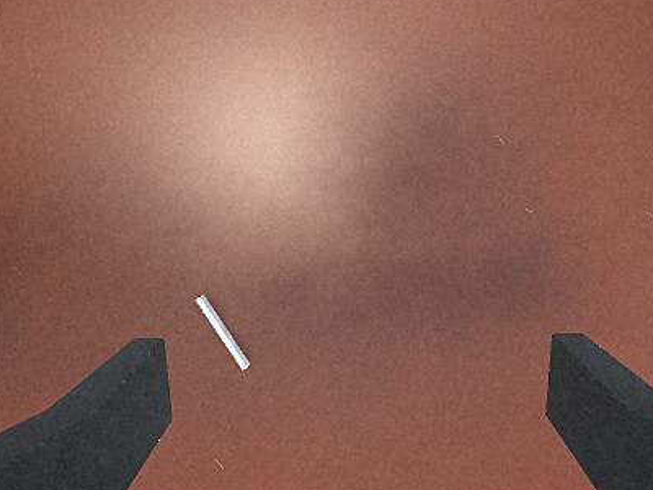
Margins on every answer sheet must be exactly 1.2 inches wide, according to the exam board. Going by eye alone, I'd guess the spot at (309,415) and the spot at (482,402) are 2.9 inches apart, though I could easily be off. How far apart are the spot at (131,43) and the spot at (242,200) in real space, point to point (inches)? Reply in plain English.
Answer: 3.1 inches or so.
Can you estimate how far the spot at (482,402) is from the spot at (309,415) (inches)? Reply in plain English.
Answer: Straight line: 3.3 inches.
